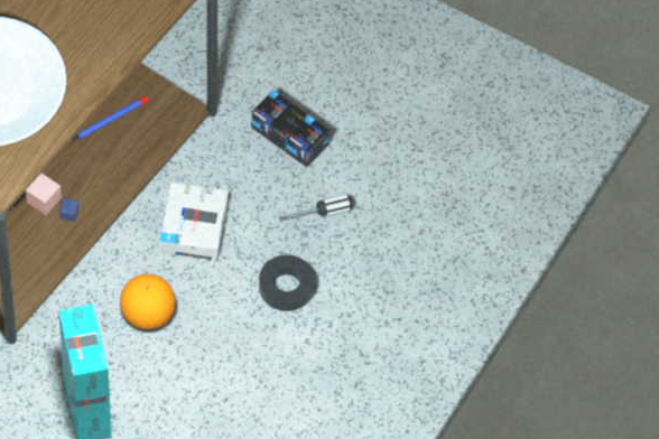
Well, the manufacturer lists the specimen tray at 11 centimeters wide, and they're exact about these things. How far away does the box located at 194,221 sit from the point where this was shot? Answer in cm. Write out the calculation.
Actual size ≈ 7.1 cm
Edge pixels: (165, 216), (223, 227)
Apparent size = √((223 − 165)² + (227 − 216)²) = 59 px
Focal length ≈ 3620 px
Distance from the camera = focal length × actual size ÷ apparent size = 3620 × 7.1 ÷ 59 = 435.6 cm
